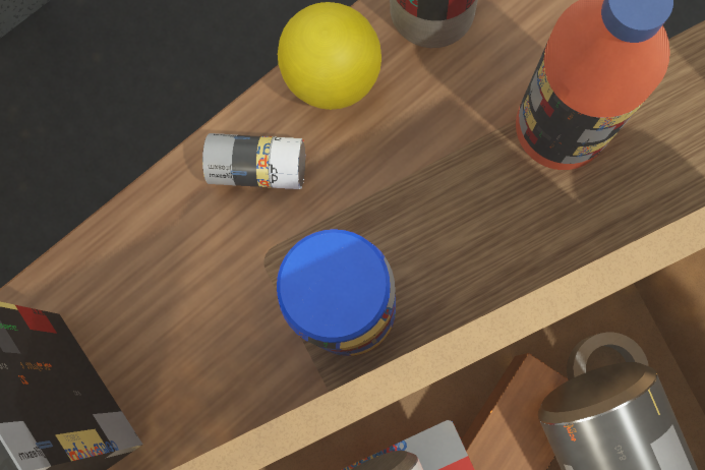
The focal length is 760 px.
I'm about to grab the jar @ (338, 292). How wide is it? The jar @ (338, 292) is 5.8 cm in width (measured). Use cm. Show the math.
Real size = 5.8 cm, as given
Answer: 5.8 cm
